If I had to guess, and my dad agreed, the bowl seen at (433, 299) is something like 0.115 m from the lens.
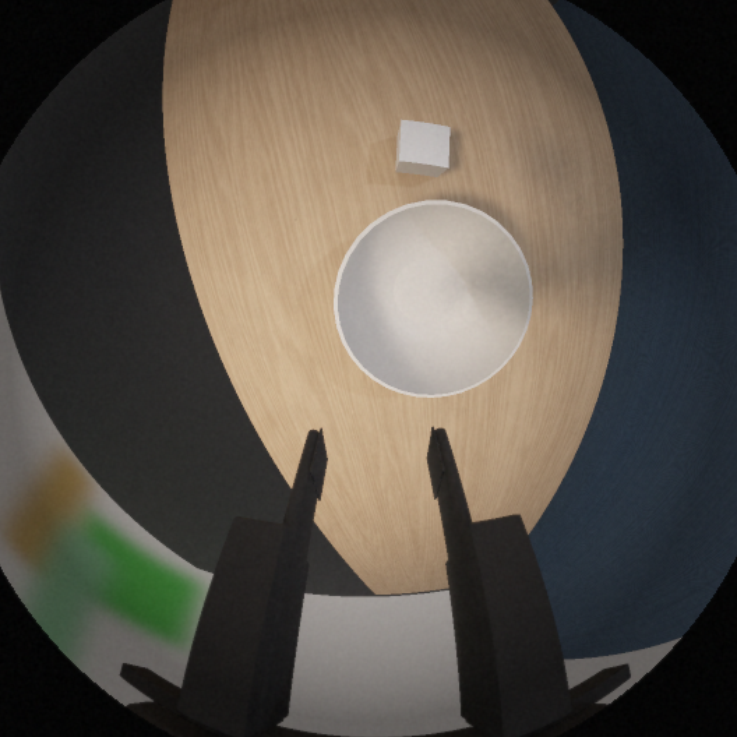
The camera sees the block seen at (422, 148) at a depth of 0.146 m.
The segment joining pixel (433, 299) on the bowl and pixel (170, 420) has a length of 1.572 m.
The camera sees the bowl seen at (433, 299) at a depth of 0.241 m.
